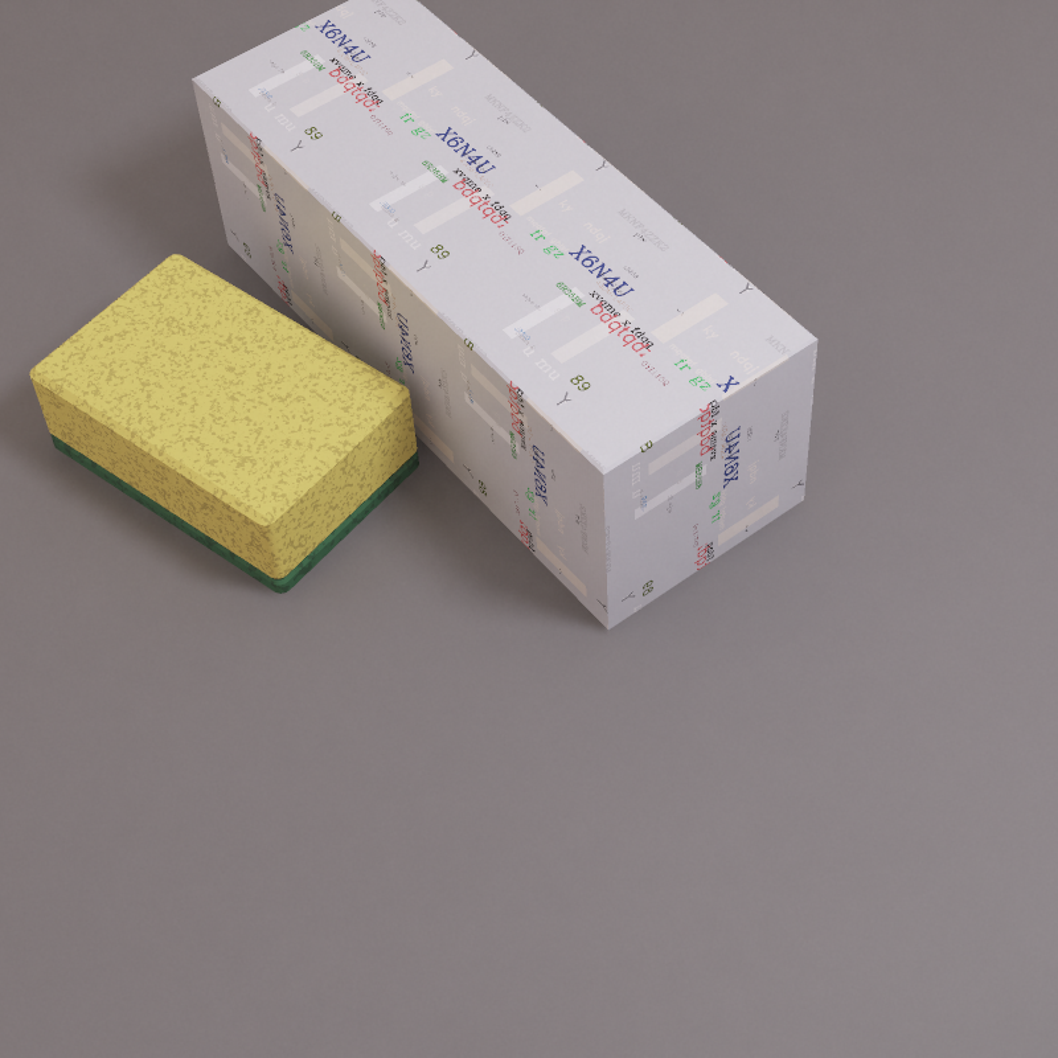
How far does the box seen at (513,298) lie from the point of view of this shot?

58.3 cm

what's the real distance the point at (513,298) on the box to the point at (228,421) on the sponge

9 cm

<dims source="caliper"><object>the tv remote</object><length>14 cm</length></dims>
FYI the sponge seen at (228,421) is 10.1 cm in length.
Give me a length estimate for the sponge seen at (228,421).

10.1 cm

